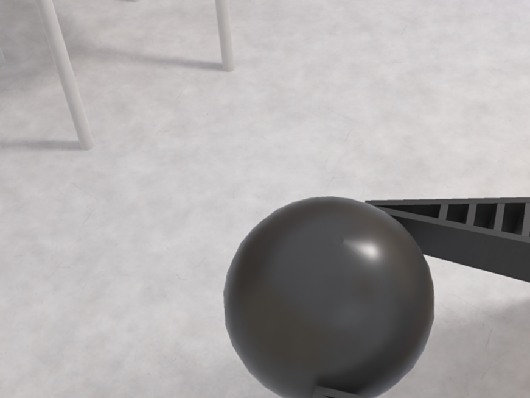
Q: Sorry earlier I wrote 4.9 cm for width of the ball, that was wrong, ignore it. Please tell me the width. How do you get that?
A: Depth ≈ 24.6 cm
Endpoints: (225, 312), (433, 286)
Size in the image = √((433 - 225)² + (312 - 286)²) = 210 px
Focal length ≈ 820 px
True size = depth × size in the image / focal length = 24.6 × 210 / 820 = 6.3 cm
